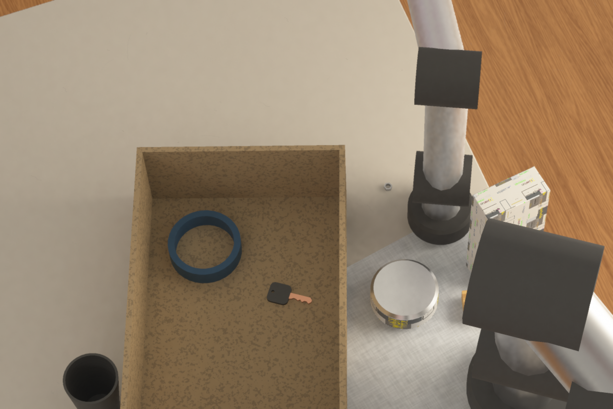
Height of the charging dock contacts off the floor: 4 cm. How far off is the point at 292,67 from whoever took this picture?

about 247 cm

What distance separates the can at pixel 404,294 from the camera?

about 225 cm

